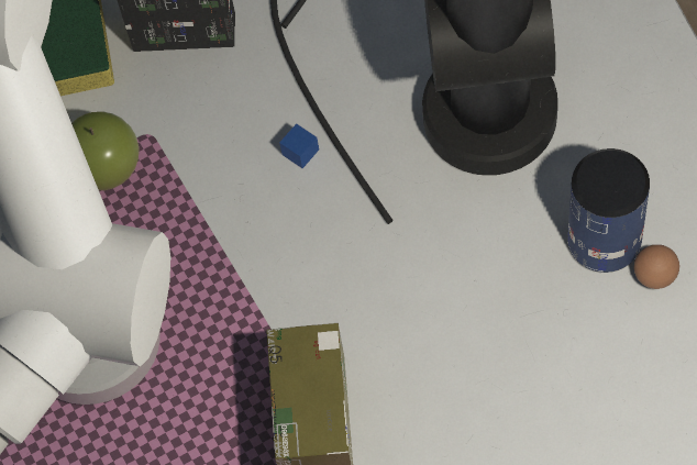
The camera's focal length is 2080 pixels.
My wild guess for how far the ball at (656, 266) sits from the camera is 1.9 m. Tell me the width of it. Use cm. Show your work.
Distance from the camera ≈ 183.5 cm
Edges: (634, 266), (678, 266)
Apparent span = 678 - 634 = 44 px
Physical span = distance from the camera · apparent span / focal length = 183.5 · 44 / 2080 = 3.9 cm
